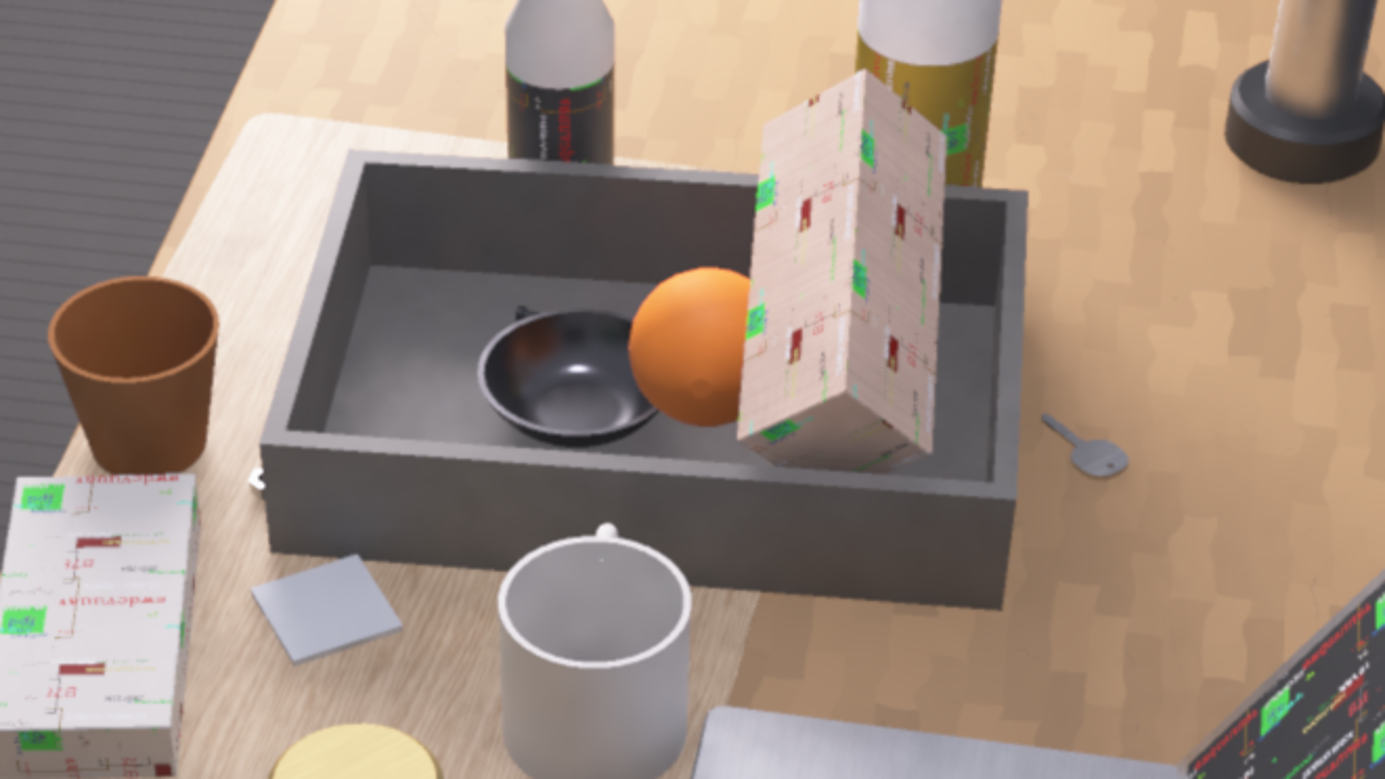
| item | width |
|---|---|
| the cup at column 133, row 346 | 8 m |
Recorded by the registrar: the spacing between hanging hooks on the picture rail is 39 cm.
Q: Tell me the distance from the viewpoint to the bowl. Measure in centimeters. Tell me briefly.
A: About 171 cm from the camera.
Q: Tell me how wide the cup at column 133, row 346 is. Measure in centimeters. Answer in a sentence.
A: Roughly 8 cm. The 8 m figure must have the wrong number or unit.
